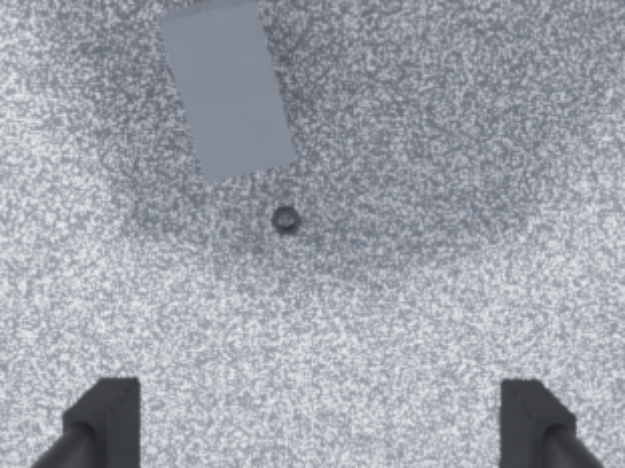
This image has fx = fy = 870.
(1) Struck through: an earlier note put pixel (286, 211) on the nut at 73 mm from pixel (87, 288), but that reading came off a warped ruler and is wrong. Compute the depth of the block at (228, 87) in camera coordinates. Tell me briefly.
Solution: Close to 354 mm.
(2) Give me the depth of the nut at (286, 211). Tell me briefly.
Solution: Close to 419 mm.
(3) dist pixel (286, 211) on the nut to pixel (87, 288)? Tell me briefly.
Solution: About 106 mm apart.
